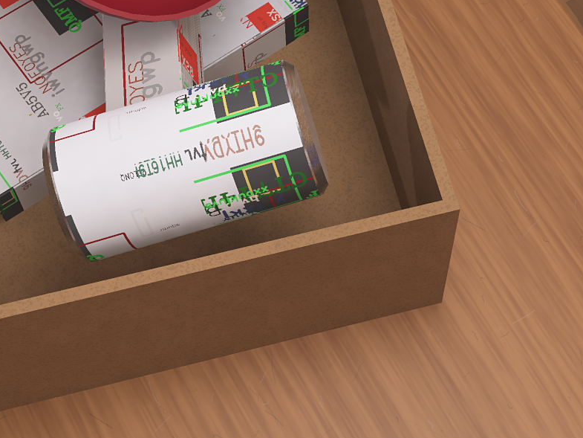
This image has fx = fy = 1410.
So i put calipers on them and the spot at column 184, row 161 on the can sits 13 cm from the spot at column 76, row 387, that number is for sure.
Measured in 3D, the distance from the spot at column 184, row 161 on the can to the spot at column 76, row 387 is 13 cm.
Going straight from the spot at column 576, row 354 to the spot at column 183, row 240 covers 17 cm.
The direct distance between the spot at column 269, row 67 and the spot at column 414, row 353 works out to 15 cm.
